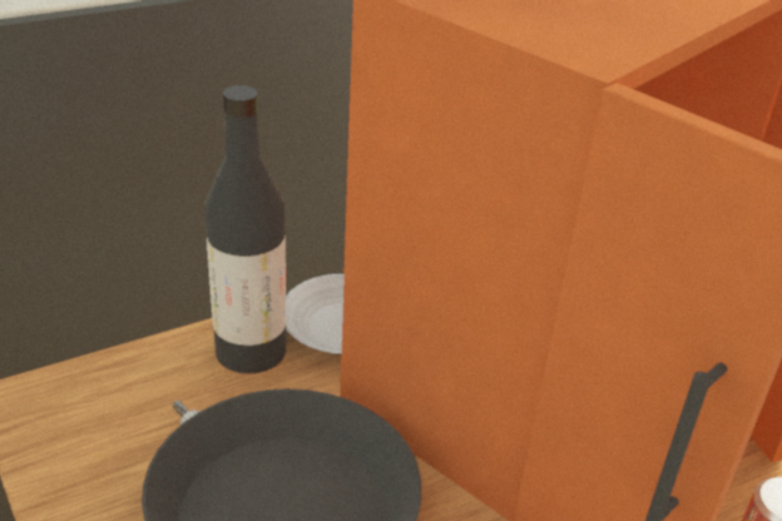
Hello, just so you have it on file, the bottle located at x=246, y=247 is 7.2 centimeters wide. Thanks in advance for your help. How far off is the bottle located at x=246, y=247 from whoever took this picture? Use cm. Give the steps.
Physical size ≈ 7.2 cm, as given
Edges: (206, 231), (283, 228)
Apparent size = √((283 − 206)² + (231 − 228)²) = 77 px
Focal length ≈ 950 px
Depth = focal length × physical size ÷ apparent size = 950 × 7.2 ÷ 77 = 88.8 cm
